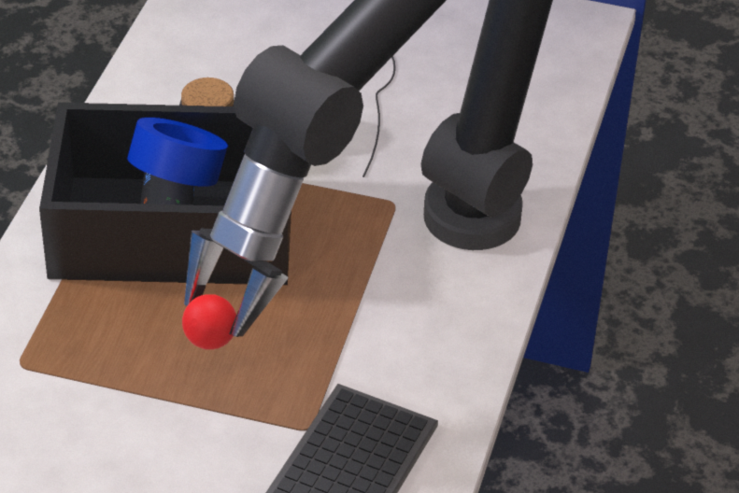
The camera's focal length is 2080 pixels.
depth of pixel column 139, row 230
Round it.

252 centimetres

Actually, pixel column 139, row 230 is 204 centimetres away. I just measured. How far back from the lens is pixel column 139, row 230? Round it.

204 centimetres

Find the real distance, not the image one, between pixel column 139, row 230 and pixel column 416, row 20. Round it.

38 centimetres

